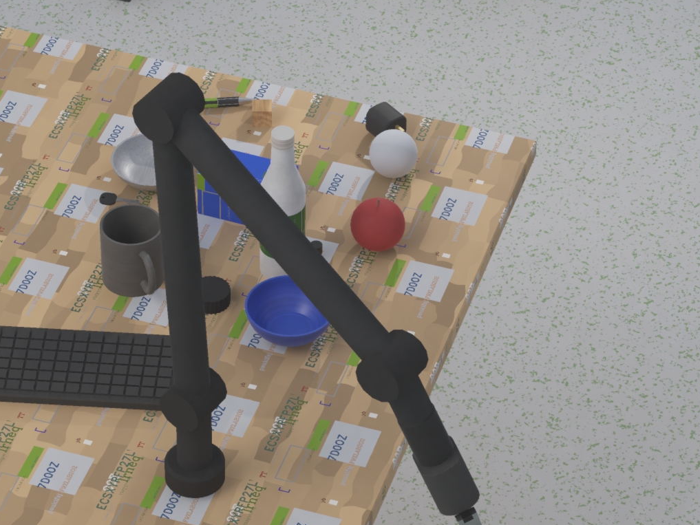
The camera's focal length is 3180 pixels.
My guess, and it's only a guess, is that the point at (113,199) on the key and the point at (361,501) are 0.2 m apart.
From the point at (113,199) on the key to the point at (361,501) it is 0.66 m.
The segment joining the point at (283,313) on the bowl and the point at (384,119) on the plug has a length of 0.39 m.
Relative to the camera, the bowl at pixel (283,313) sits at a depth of 4.16 m.
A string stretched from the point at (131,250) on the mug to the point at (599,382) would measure 1.12 m.
